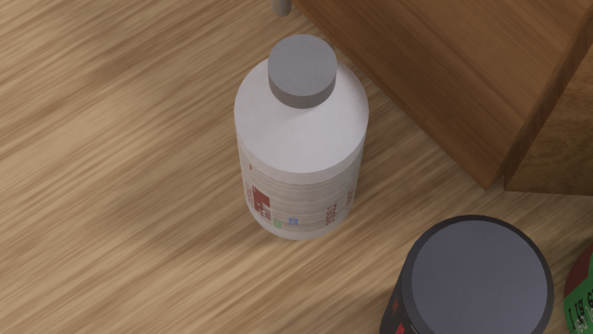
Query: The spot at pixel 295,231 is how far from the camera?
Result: about 52.9 cm
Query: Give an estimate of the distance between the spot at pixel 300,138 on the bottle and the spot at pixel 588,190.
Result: about 20.1 cm
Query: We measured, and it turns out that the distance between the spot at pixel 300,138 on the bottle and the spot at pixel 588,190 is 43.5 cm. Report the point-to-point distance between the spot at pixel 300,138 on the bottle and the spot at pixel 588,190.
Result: 43.5 cm
